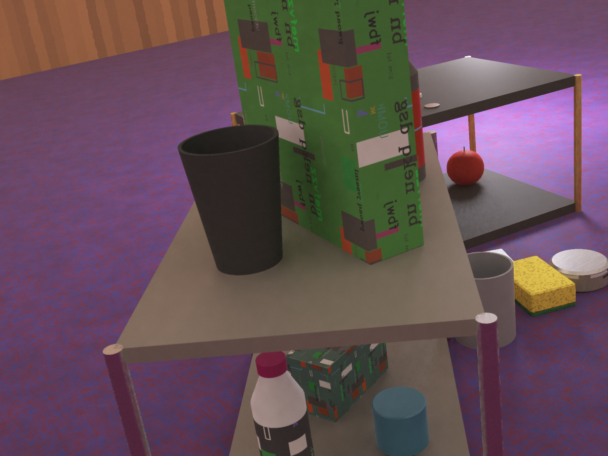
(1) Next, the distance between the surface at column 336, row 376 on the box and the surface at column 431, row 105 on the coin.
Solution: About 53.6 centimetres.
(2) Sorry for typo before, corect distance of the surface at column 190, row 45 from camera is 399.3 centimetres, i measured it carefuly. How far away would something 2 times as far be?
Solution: Going by the figure you gave, it's 798.6 centimetres.
